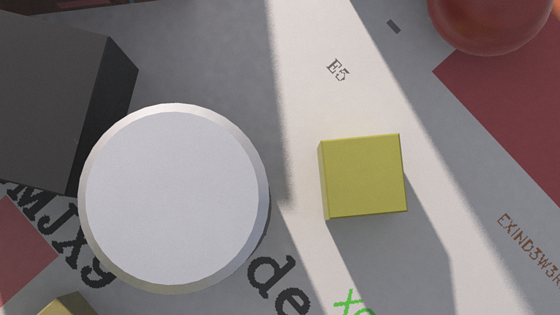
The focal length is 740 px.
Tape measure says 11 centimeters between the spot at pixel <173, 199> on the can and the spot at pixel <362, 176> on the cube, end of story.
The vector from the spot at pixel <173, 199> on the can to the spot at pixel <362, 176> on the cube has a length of 11 centimeters.
